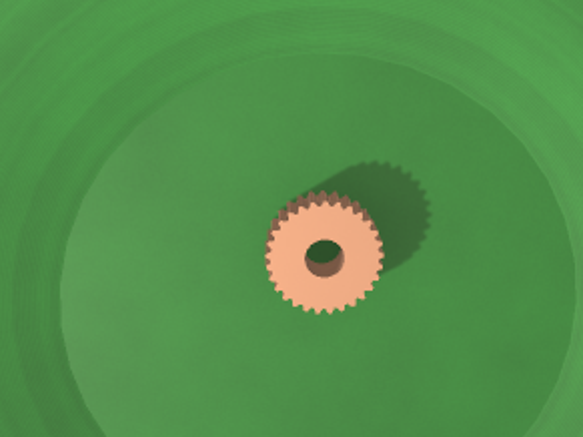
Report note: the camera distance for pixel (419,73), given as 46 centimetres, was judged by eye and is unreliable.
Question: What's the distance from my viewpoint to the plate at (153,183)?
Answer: 21.4 centimetres

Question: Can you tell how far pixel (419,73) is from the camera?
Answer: 20.9 centimetres

